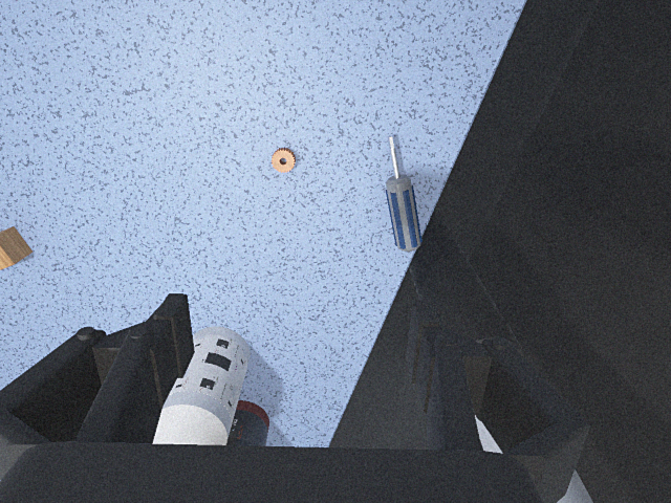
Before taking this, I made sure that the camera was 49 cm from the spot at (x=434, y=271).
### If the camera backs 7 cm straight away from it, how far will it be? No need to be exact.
56 cm

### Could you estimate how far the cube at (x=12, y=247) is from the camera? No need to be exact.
33 cm

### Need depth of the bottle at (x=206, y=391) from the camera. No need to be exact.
31 cm

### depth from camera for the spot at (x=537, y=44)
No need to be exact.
74 cm

